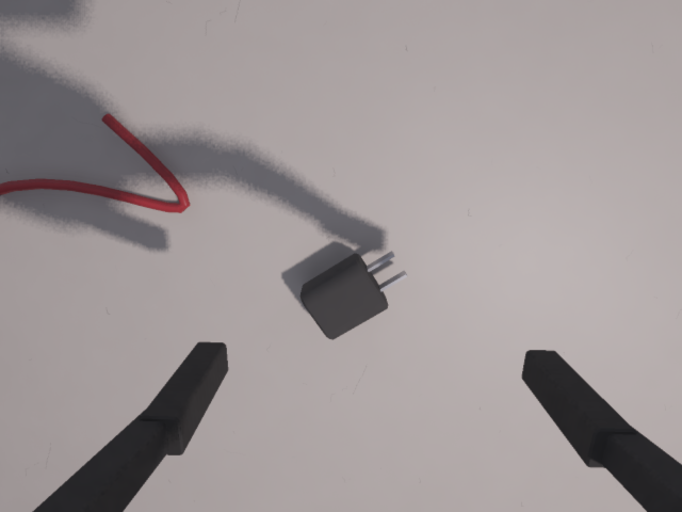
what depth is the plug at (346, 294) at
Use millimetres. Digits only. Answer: 180
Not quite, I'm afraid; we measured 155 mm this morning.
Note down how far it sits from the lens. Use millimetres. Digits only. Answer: 155
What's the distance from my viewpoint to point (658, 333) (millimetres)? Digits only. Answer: 183
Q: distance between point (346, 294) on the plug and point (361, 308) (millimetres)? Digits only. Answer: 9
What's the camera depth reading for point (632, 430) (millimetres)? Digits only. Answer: 76
